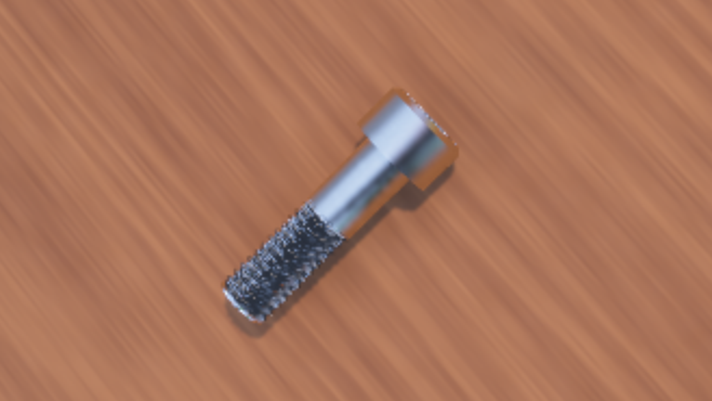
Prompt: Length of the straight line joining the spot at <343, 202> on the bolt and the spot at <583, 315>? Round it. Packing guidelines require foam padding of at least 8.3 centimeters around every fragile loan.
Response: 4 centimeters.

